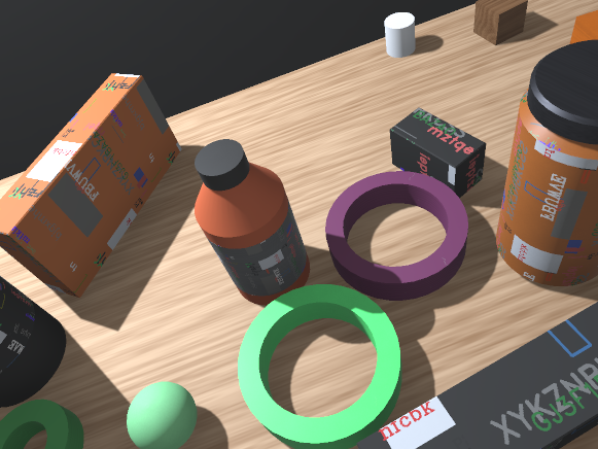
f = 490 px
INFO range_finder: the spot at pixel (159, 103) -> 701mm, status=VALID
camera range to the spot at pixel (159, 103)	701mm
